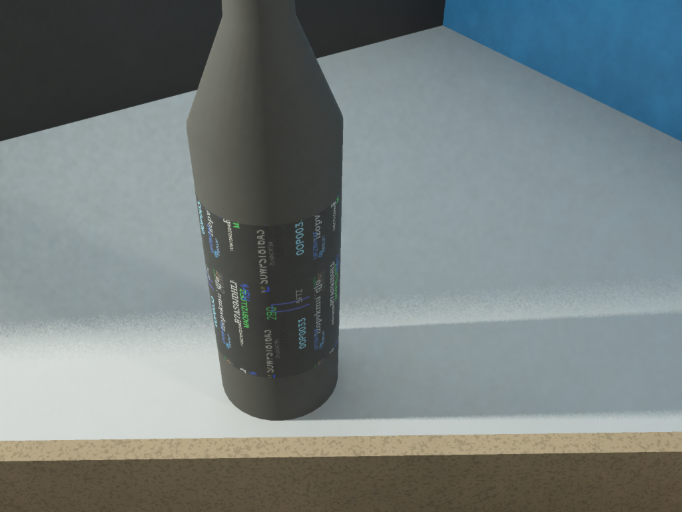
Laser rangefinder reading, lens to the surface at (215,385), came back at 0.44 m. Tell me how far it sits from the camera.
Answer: 0.44 m
